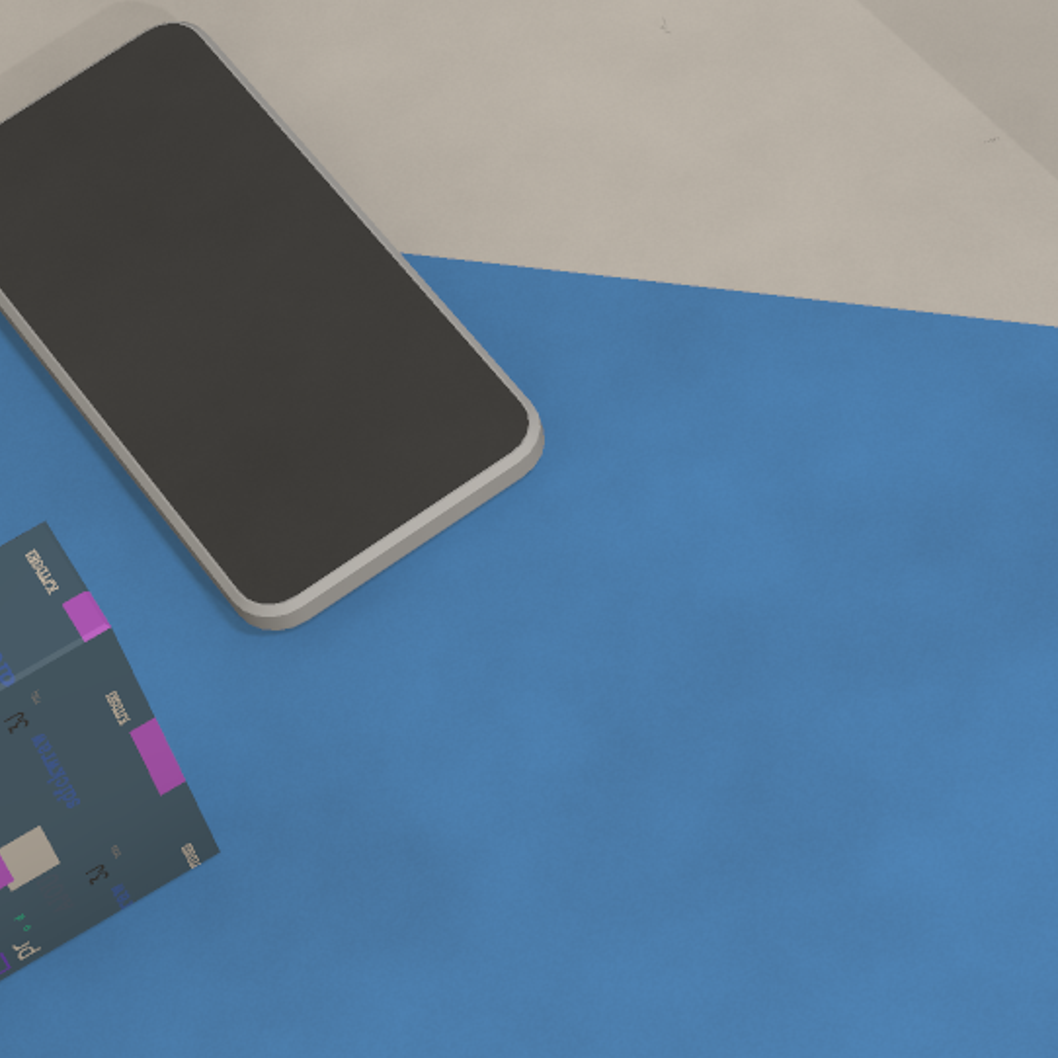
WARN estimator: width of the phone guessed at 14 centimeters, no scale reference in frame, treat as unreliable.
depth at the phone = 97.7 centimeters.
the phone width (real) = 7.3 centimeters.
